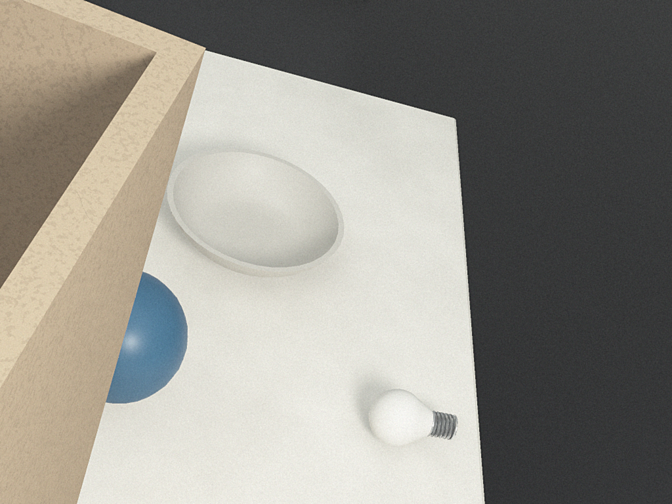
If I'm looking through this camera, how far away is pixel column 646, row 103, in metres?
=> 2.377
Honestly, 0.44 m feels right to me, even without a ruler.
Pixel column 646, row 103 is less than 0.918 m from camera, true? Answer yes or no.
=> no
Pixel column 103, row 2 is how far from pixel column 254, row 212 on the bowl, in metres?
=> 1.507
